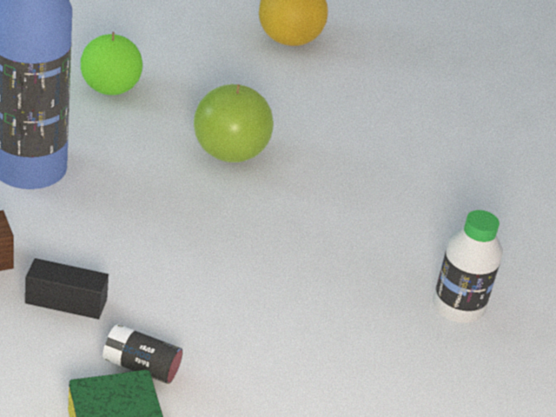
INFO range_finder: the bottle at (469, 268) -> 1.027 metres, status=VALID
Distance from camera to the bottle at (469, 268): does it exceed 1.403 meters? no
